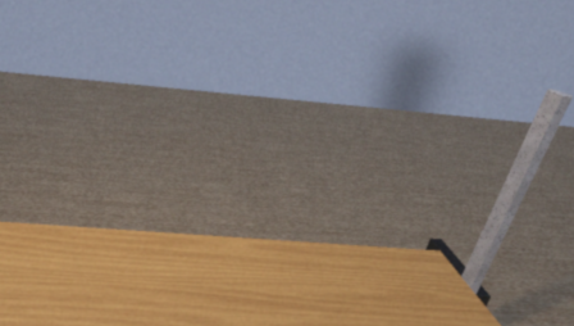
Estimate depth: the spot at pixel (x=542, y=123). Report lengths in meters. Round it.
Approximately 1.47 m

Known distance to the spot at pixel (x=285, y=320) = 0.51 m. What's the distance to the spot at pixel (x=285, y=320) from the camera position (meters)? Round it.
0.51 m

